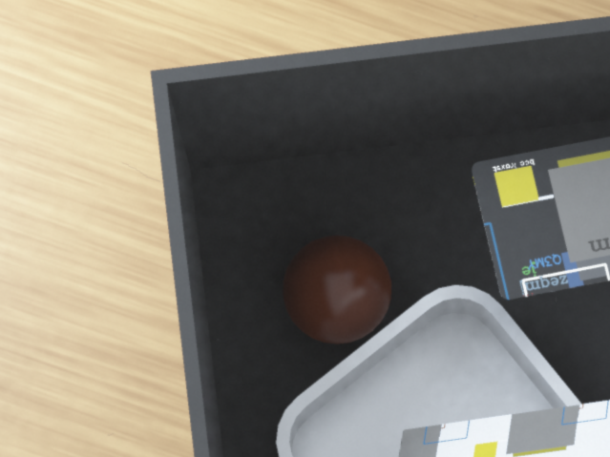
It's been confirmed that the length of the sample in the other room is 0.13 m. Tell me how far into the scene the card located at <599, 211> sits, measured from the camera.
In camera coordinates, the card located at <599, 211> has a depth of 1.35 m.
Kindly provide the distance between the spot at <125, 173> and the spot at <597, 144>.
Measured point to point, the spot at <125, 173> and the spot at <597, 144> are 0.22 m apart.
